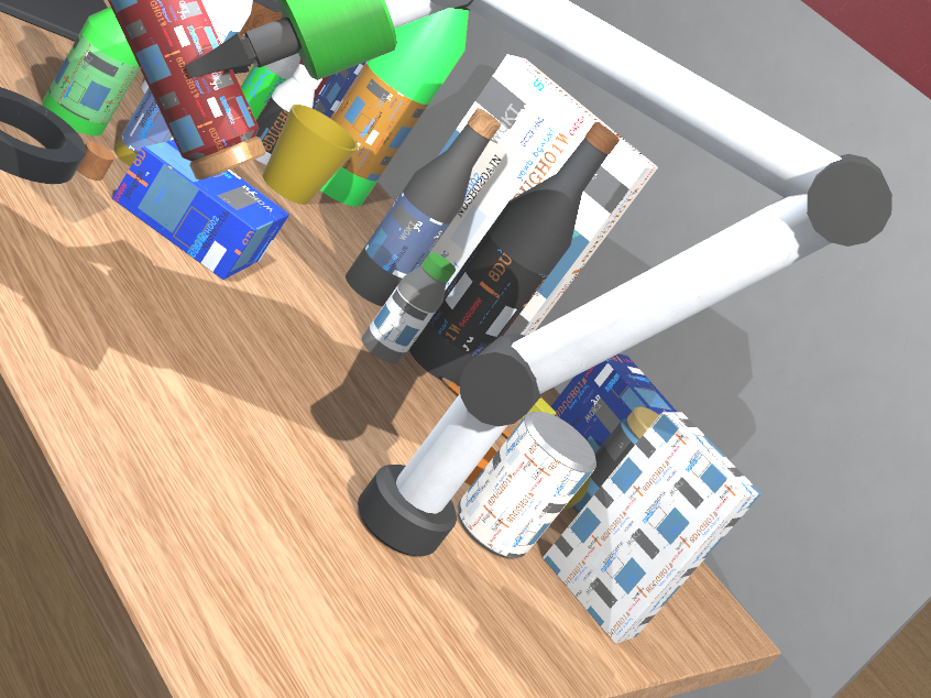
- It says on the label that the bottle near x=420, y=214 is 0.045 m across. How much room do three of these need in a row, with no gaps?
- 0.135 m.
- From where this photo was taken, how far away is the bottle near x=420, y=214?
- About 0.94 m.
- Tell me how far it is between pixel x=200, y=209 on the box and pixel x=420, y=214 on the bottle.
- About 0.178 m.
